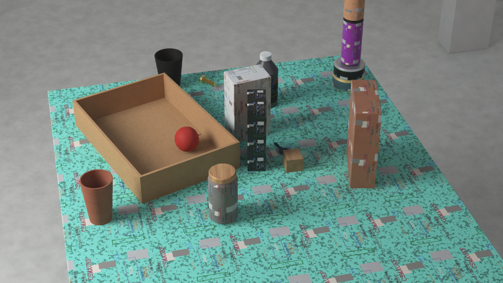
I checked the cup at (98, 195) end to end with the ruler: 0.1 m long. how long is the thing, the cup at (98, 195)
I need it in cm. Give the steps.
True size: about 10.0 cm, as given
No estimate is needed, so the answer is 10.0 cm.
